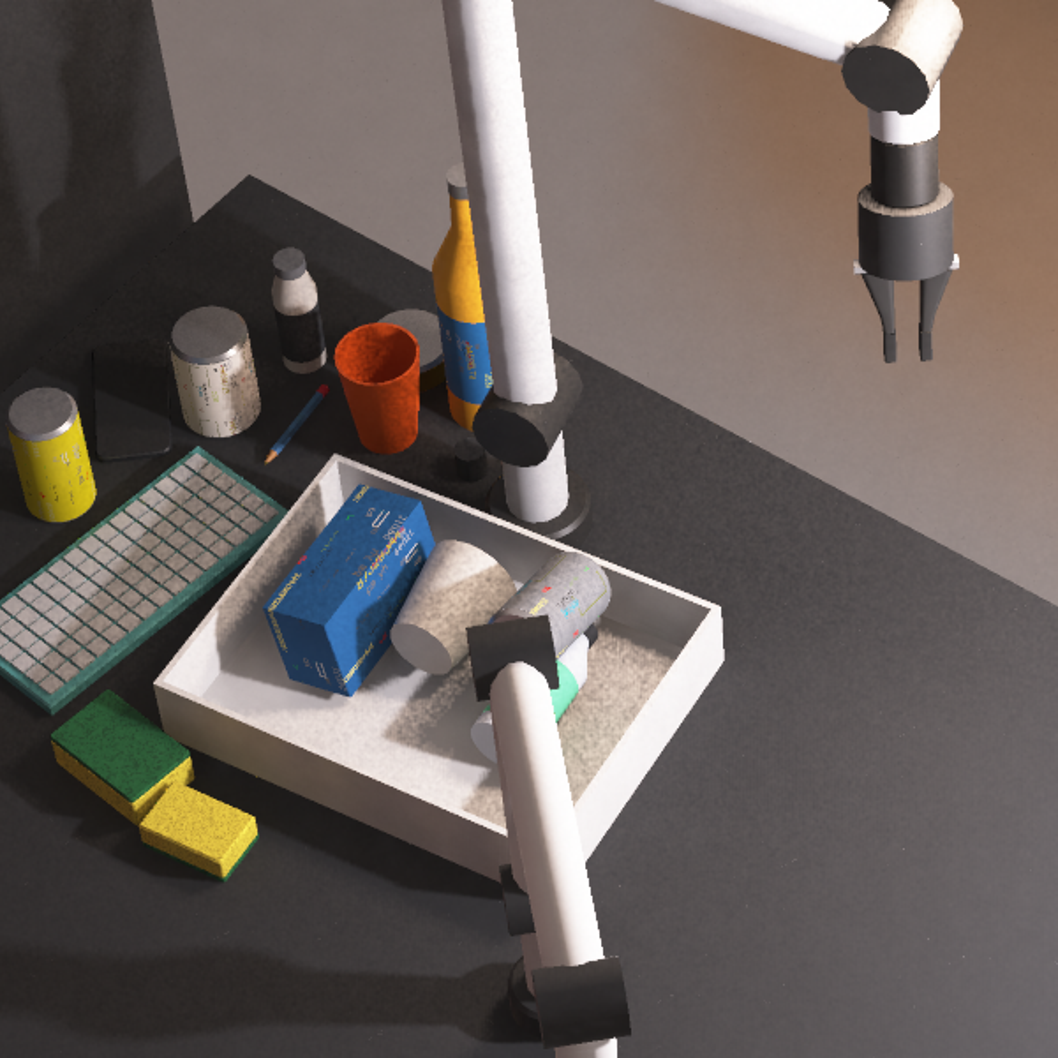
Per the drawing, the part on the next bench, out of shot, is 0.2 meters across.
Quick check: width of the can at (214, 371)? 0.07 meters.
